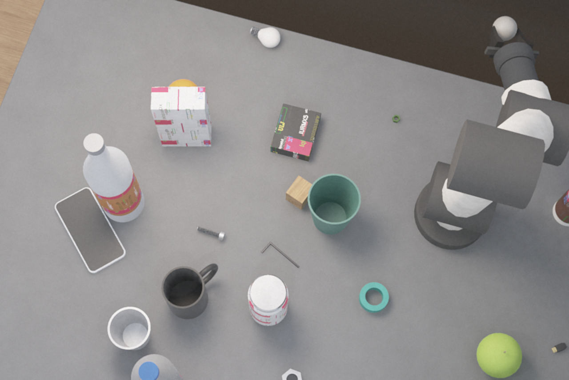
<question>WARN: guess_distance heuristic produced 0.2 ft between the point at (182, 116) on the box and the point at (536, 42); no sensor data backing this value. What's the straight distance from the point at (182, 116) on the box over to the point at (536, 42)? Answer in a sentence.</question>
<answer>I'd say 2.4 ft.</answer>
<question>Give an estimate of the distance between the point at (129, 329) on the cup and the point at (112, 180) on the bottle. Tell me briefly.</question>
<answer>Approximately 0.9 ft.</answer>
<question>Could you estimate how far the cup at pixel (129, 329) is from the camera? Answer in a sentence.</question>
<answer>I'd estimate 5.3 ft.</answer>
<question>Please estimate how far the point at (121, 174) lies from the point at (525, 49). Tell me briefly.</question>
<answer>Somewhere around 2.3 ft.</answer>
